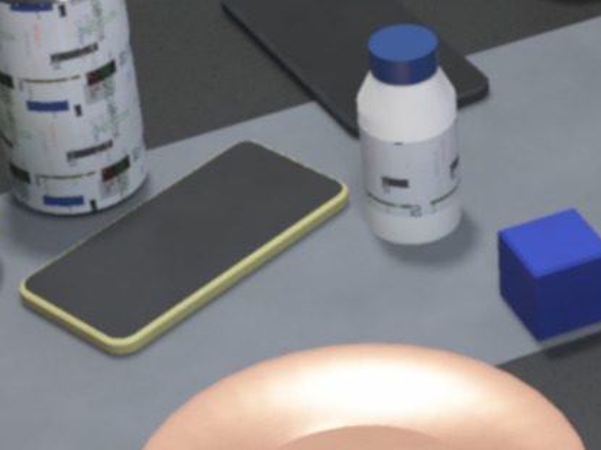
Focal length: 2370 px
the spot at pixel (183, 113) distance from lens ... 117.1 centimeters
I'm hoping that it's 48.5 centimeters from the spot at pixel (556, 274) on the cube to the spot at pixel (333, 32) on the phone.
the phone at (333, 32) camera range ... 120.5 centimeters
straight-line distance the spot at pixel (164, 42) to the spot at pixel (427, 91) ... 23.8 centimeters
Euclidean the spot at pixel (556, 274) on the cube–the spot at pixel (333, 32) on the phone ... 26.5 centimeters
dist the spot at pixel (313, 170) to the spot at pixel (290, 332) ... 11.1 centimeters
